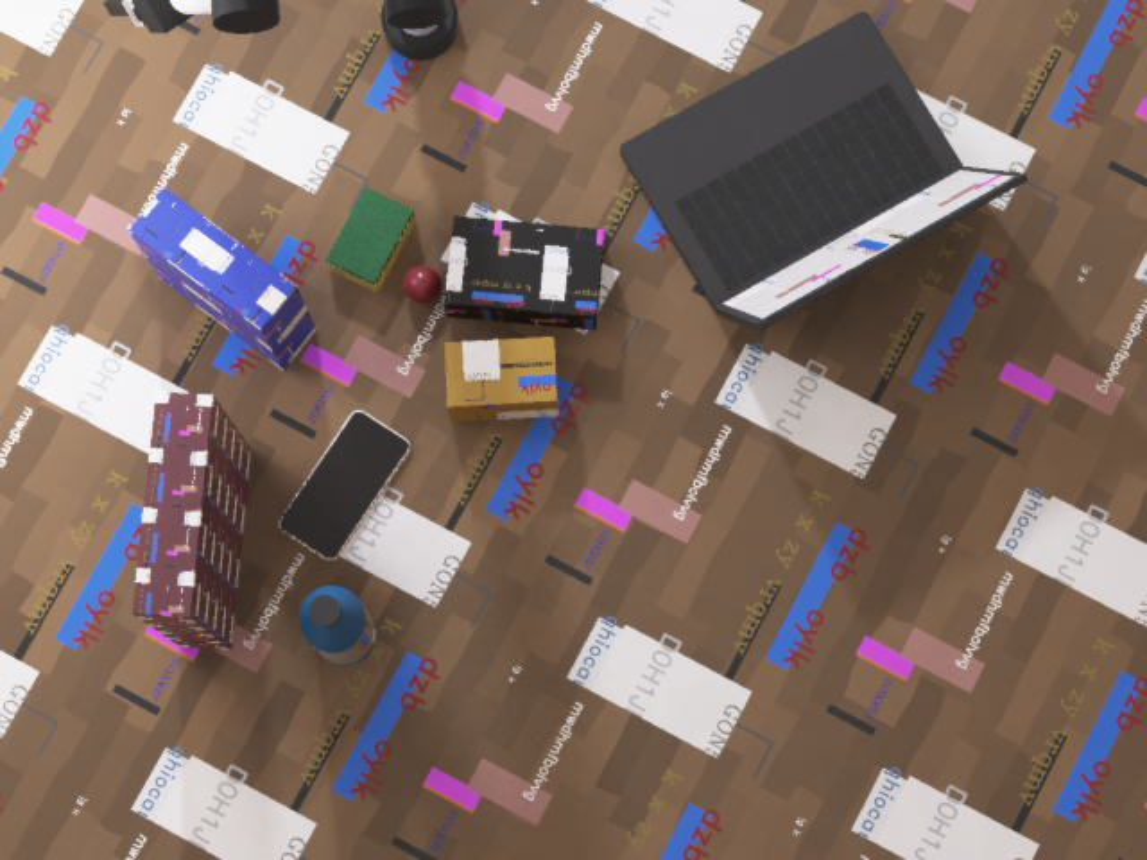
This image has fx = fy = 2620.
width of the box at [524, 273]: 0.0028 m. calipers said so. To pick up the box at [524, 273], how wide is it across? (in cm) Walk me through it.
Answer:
0.0028 m can't be right, so I'll go by the picture.
Depth ~ 272.0 cm
Edge pixels: (519, 323), (529, 223)
Size in the image = sqrt((529 - 519)**2 + (323 - 223)**2) = 100 px
Physical size = depth * size in the image / focal length = 272.0 * 100 / 2620 = 10.4 cm
